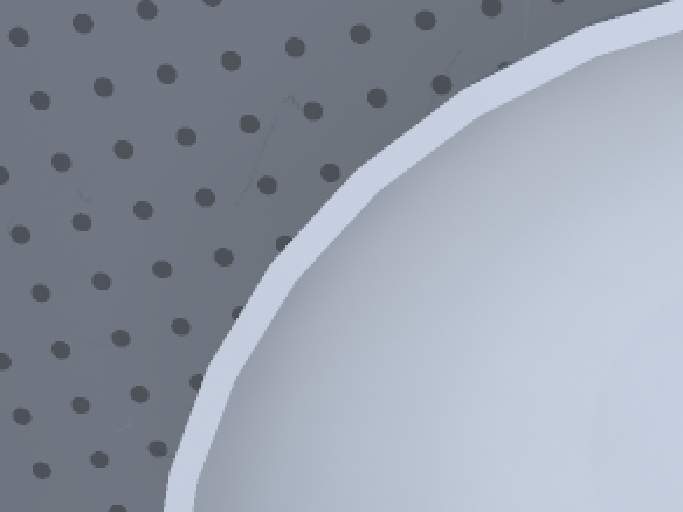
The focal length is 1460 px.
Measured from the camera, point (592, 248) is 19 cm away.
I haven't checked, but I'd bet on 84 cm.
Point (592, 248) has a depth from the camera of 19 cm.
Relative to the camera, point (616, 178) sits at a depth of 18 cm.
